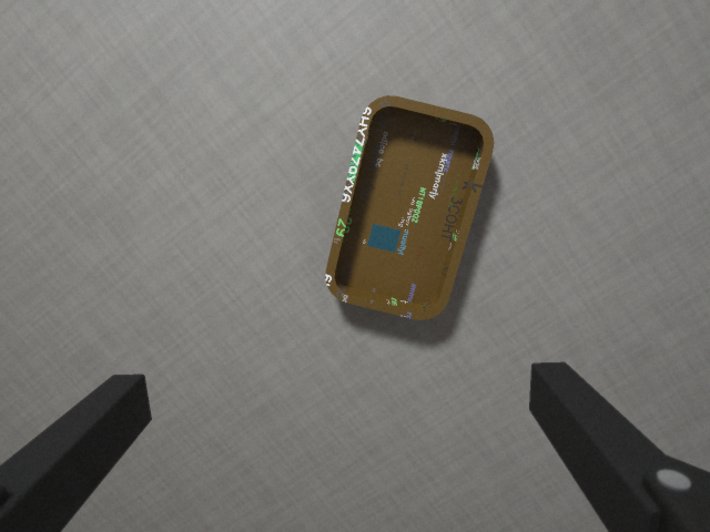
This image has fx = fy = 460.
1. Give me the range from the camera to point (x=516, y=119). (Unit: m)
0.228
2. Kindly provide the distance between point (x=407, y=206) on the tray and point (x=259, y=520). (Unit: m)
0.215
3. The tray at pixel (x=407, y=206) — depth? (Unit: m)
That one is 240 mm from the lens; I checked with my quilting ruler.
0.24
